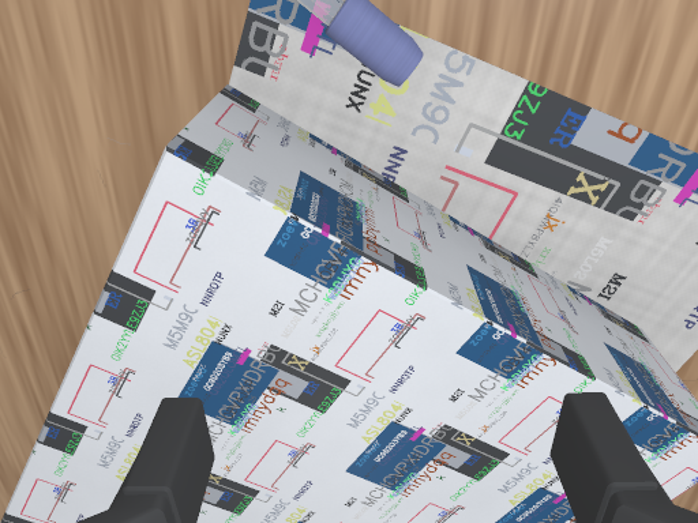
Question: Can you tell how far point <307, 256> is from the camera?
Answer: 14.8 cm

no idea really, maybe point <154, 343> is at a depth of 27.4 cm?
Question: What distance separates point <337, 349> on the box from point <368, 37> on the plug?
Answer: 10.5 cm

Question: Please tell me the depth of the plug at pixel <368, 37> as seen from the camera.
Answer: 17.5 cm

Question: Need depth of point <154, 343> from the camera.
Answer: 16.5 cm

